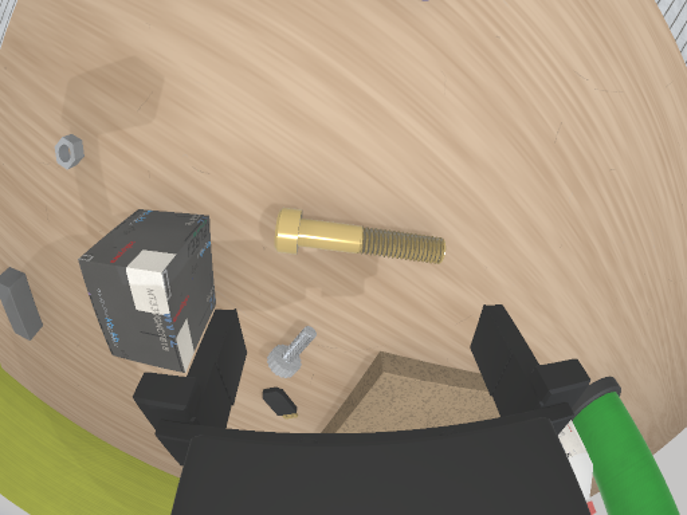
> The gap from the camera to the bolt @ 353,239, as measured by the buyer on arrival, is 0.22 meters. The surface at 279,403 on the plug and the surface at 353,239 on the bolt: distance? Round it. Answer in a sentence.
It comes to 0.23 meters.
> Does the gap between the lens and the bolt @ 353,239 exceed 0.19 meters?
yes
